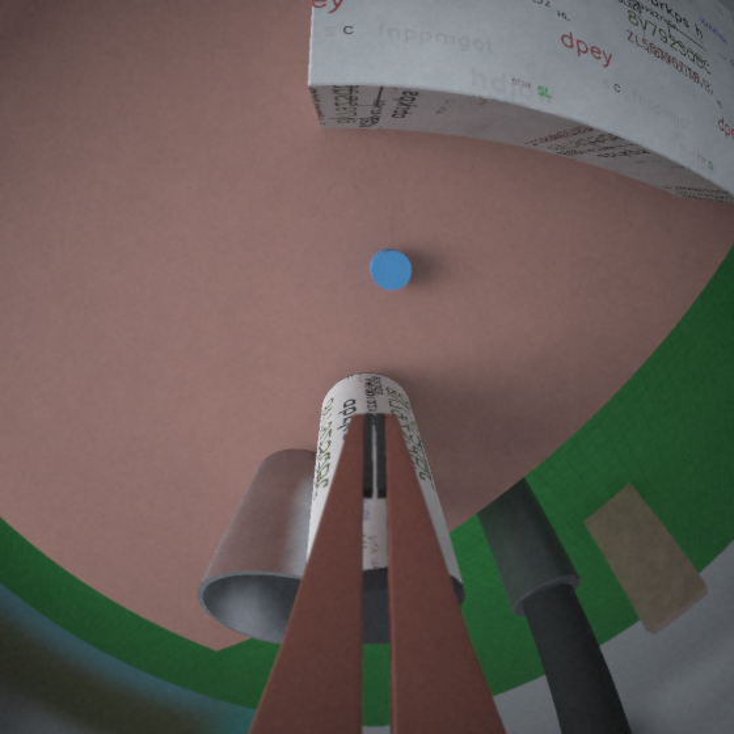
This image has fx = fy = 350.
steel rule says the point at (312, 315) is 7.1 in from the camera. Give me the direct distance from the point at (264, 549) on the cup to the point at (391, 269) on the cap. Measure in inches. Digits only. 5.4
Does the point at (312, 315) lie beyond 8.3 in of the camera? nope
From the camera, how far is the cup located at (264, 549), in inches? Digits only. 5.2
